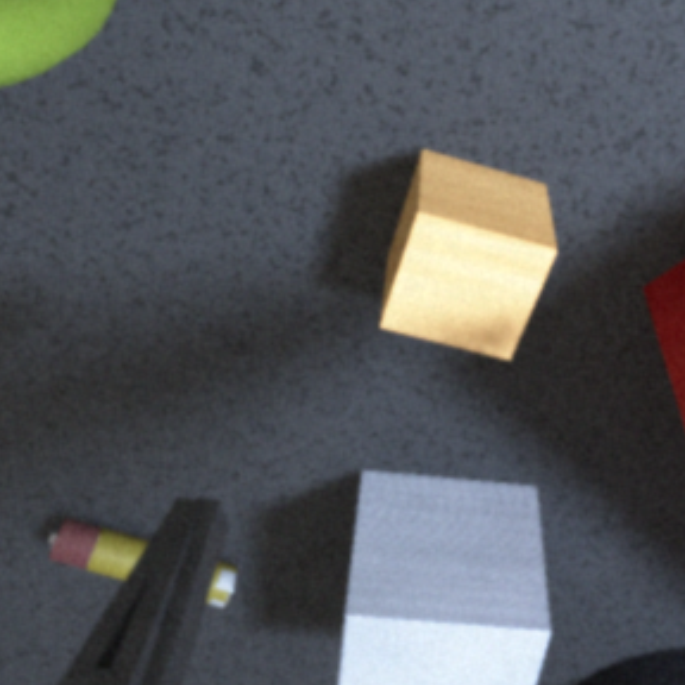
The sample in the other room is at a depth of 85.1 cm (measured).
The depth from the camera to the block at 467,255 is 16.1 cm.
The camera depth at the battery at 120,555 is 24.1 cm.
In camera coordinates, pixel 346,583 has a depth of 25.4 cm.
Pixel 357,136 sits 17.7 cm from the camera.
